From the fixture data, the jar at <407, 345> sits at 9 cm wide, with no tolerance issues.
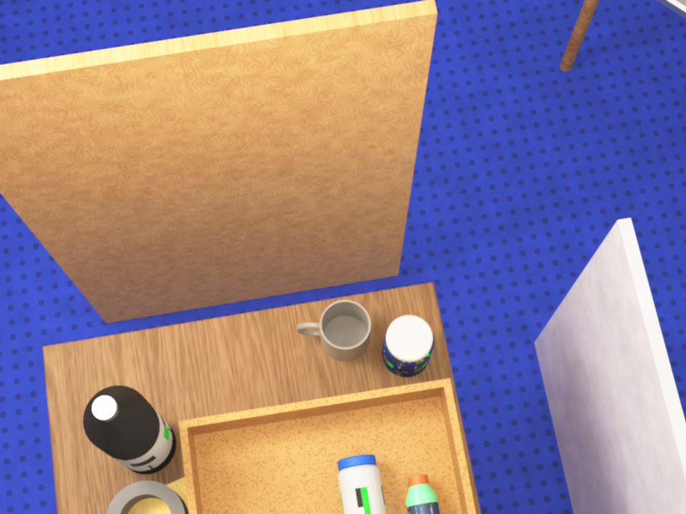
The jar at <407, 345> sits 203 cm from the camera.
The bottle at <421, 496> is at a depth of 202 cm.
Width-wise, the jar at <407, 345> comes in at 9 cm.
